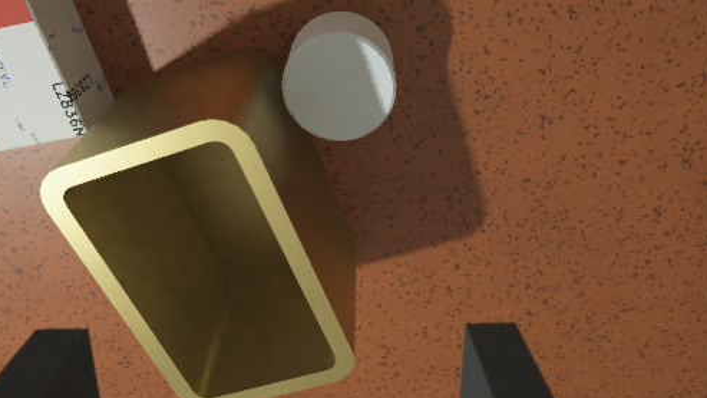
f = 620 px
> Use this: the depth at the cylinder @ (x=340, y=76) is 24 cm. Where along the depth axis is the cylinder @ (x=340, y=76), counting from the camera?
Using the given value, 24 cm.
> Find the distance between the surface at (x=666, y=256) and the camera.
It's 32 cm away.
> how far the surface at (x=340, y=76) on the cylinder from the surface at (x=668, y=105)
I get 15 cm.
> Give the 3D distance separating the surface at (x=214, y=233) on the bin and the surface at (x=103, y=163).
11 cm
